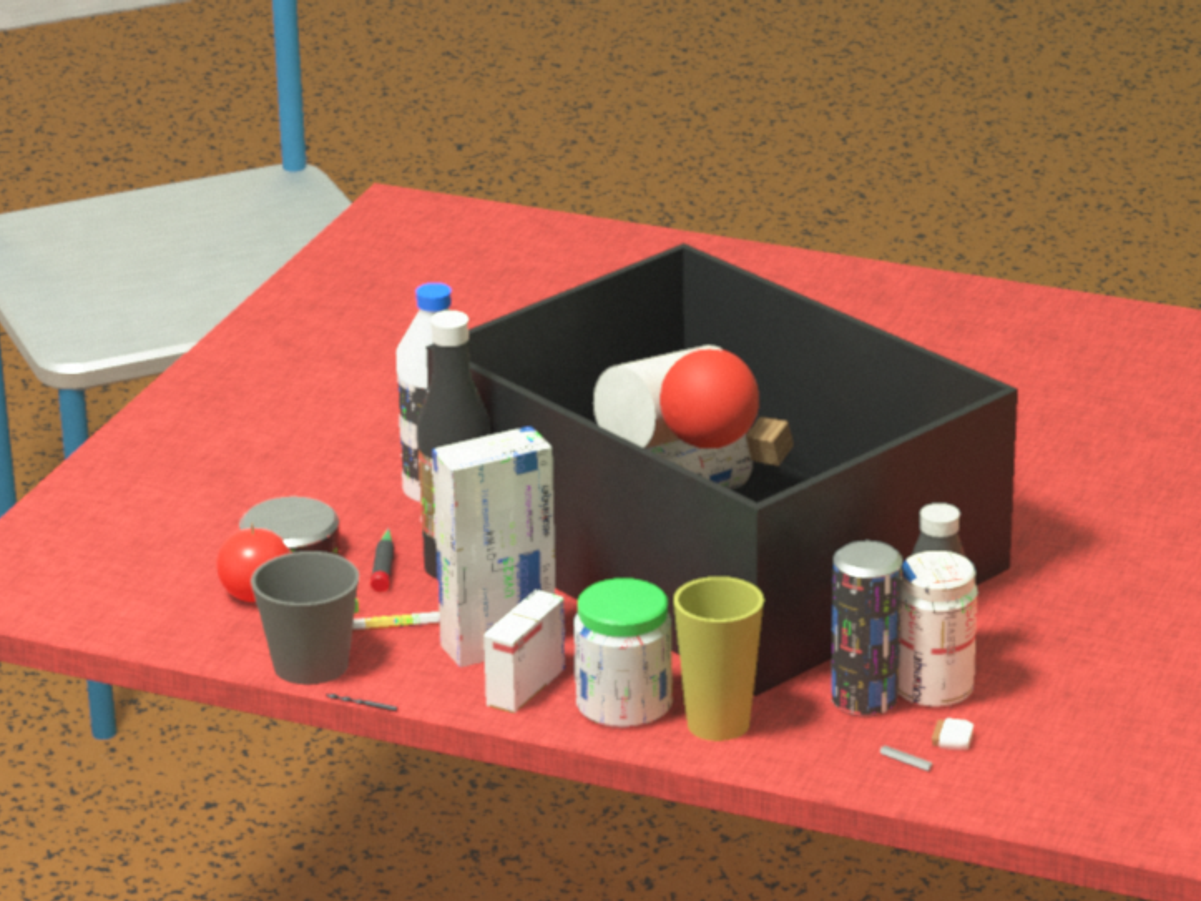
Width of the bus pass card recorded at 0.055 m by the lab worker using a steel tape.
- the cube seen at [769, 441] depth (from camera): 3.25 m
